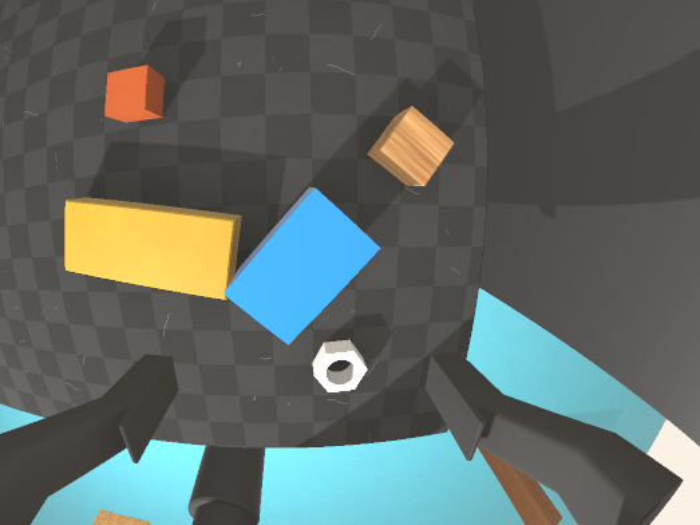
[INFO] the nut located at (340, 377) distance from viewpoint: 27.1 cm
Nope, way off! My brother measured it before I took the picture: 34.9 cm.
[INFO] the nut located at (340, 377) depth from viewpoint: 34.9 cm
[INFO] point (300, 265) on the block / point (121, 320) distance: 23.8 cm
